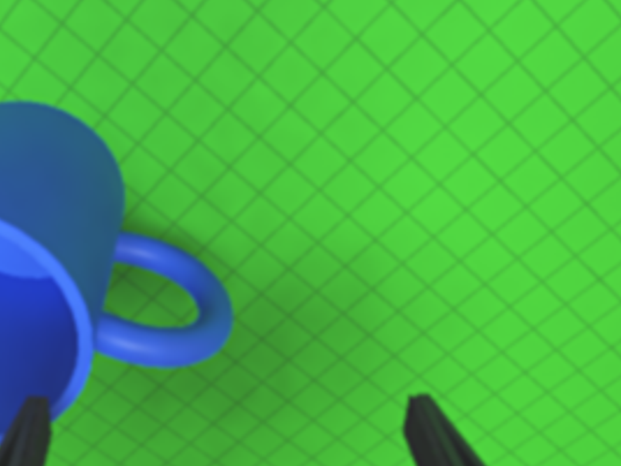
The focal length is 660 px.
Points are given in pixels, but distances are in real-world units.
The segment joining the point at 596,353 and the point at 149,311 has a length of 16.8 cm.
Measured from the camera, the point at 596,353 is 27.5 cm away.
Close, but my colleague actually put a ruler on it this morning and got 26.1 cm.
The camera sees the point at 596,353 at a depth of 26.1 cm.
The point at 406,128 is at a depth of 21 cm.
